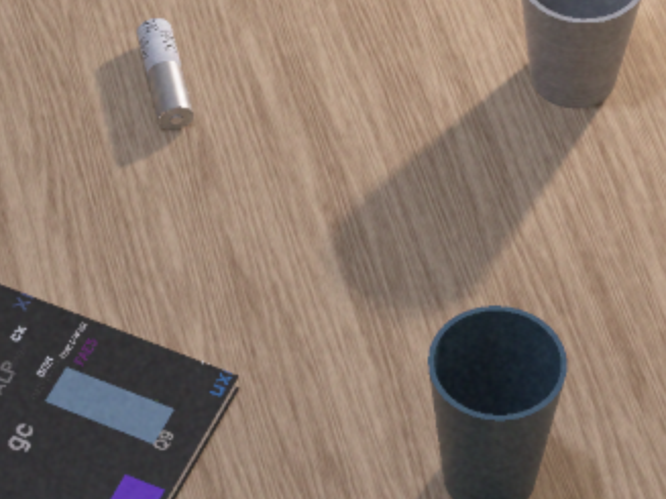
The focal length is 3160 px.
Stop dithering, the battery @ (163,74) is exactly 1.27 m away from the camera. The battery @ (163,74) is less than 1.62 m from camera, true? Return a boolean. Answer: true
